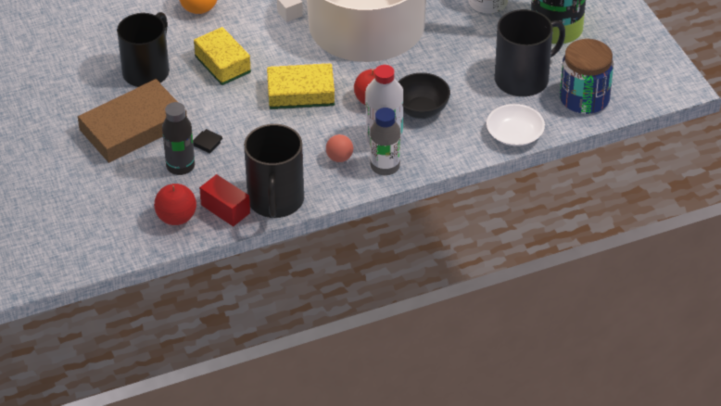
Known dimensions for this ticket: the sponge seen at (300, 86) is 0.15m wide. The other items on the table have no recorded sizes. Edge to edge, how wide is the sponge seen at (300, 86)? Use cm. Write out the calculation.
True size = 15.0 cm (given)
Answer: 15.0 cm
